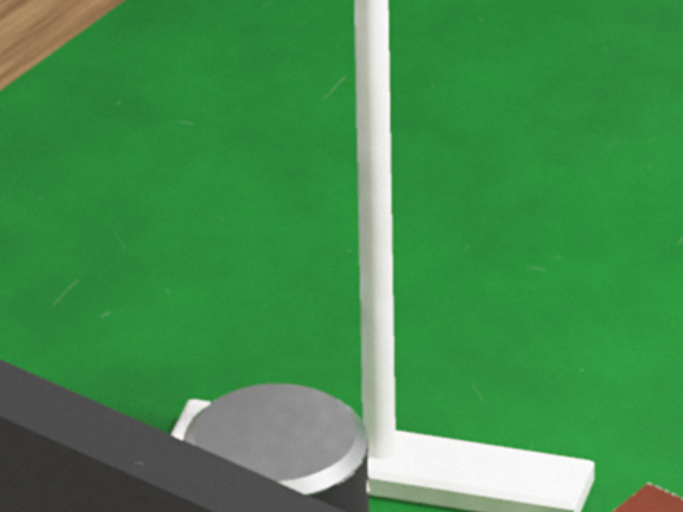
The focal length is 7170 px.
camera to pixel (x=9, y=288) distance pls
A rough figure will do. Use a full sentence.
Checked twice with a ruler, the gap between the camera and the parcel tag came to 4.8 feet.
The camera is separated from pixel (x=9, y=288) by 9 feet.

